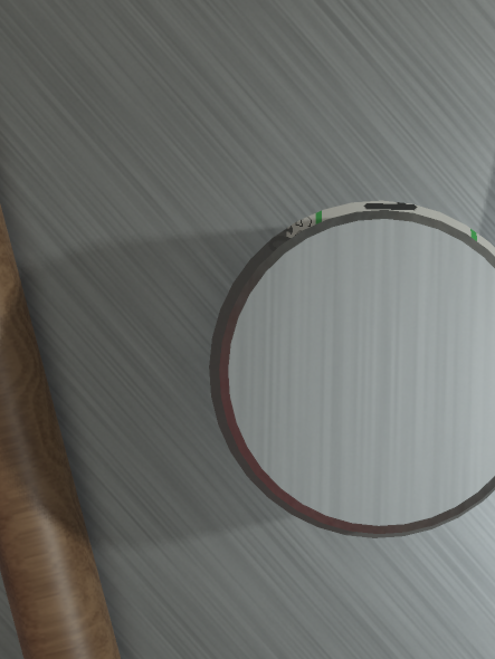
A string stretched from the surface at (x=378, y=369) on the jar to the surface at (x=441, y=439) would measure 2 cm.
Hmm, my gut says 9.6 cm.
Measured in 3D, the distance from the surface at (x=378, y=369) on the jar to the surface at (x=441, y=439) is 2 cm.
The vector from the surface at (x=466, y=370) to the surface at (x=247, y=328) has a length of 4.7 cm.
